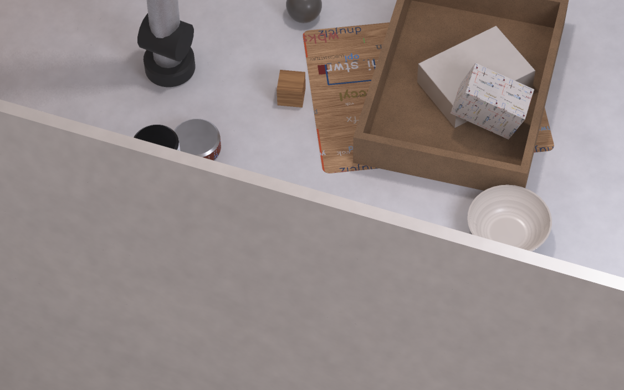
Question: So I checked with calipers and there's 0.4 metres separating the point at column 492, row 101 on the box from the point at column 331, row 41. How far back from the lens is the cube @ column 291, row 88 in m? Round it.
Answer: 3 metres

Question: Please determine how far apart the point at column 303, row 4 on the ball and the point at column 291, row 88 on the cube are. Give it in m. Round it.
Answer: 0.2 metres

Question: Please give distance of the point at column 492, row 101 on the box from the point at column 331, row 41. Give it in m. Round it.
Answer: 0.4 metres

